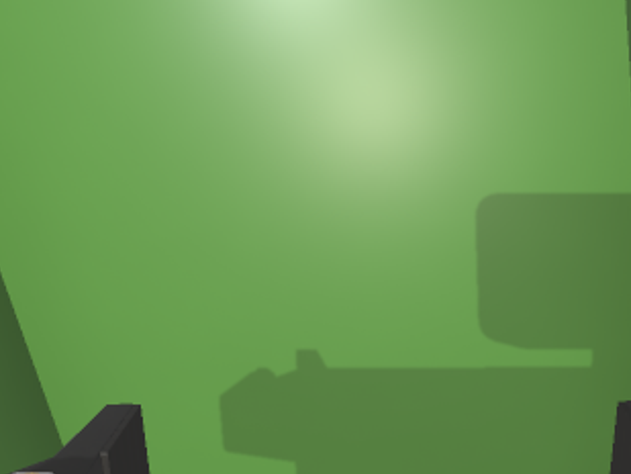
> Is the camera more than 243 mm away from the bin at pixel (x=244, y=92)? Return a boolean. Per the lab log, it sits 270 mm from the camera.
True
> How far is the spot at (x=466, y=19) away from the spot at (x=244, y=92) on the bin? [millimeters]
99 mm.
